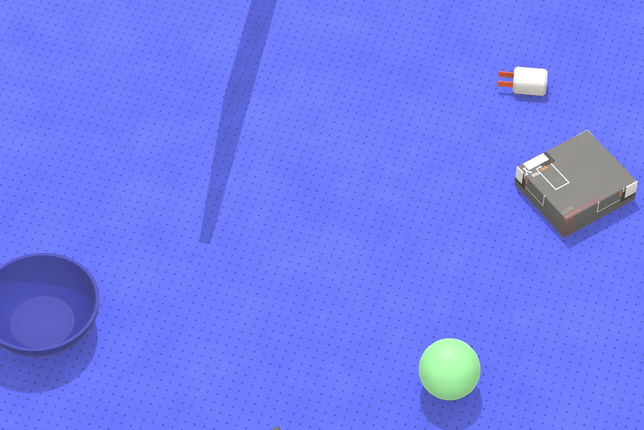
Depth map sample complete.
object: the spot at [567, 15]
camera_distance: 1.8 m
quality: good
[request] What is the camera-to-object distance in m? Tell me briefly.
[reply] 1.8 m, going by the figure you gave.
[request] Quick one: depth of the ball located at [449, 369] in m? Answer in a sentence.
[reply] The depth is 1.52 m.
